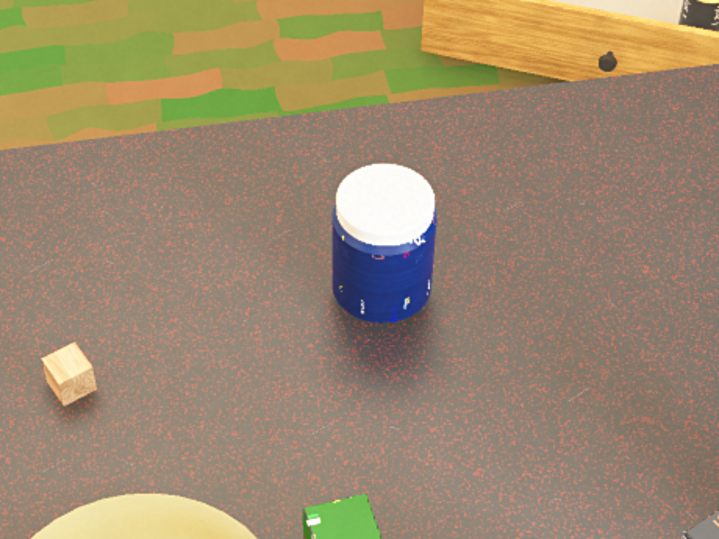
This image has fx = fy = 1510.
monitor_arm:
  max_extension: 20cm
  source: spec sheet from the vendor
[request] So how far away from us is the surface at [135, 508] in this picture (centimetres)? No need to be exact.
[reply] 100cm
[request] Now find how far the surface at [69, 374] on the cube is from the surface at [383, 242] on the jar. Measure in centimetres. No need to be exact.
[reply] 24cm
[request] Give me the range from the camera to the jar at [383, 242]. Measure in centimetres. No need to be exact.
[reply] 106cm
